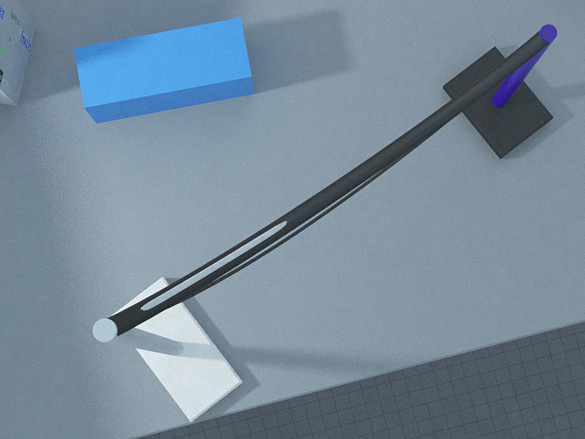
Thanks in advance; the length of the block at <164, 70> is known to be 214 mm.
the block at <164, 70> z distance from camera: 1466 mm.
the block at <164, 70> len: 214 mm.
